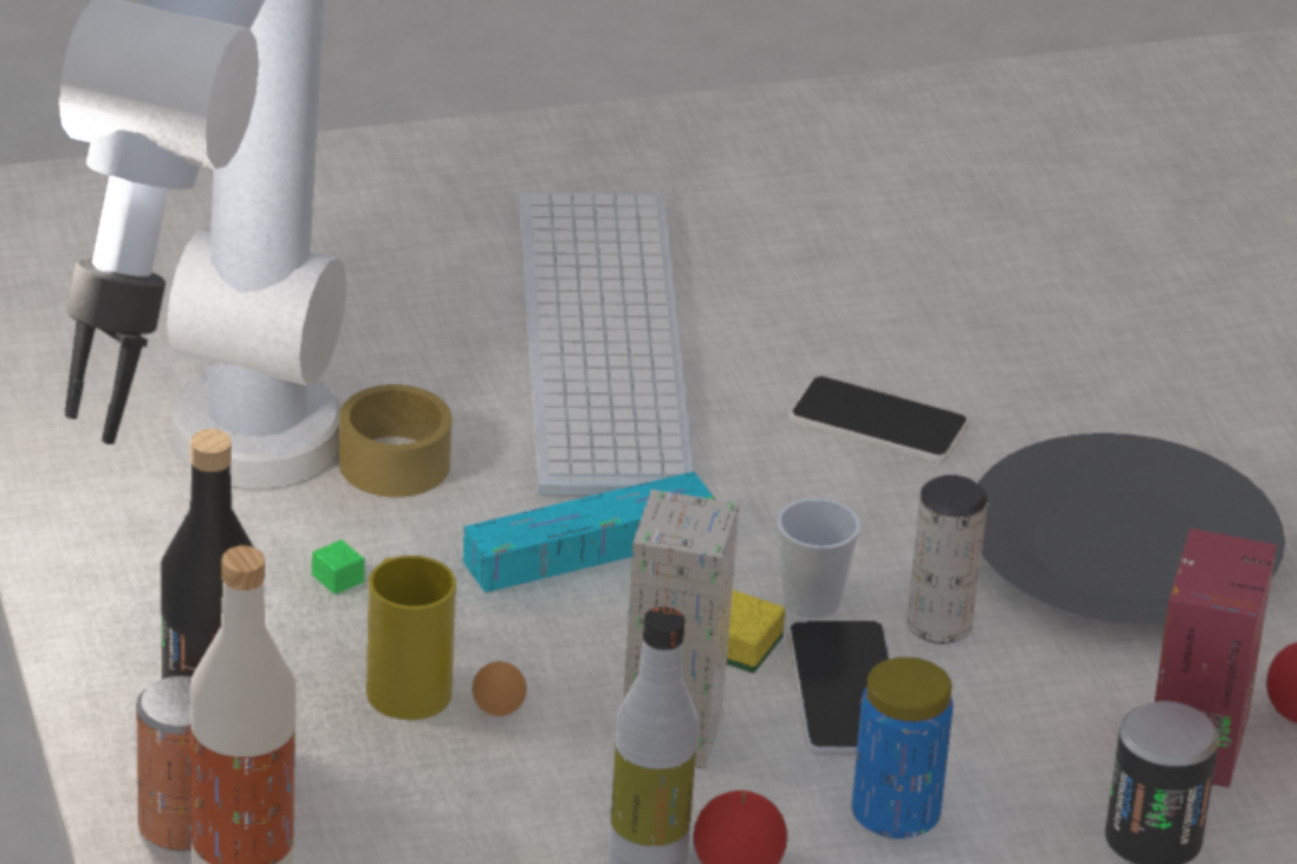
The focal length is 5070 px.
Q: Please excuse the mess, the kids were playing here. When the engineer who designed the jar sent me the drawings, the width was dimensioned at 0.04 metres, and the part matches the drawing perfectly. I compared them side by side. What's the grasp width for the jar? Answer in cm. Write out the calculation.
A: Real span = 4.0 cm (from the question)
No estimate is needed, so the answer is 4.0 cm.
